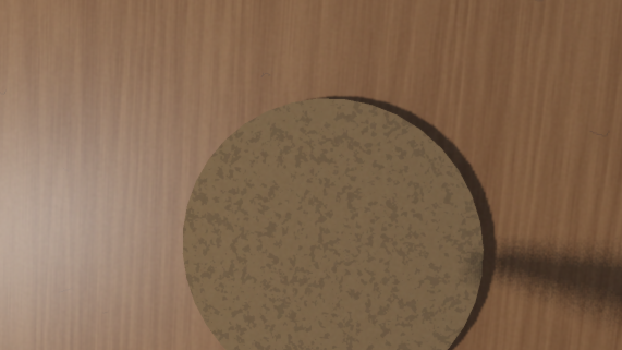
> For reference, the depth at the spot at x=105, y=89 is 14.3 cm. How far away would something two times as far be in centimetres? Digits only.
28.6
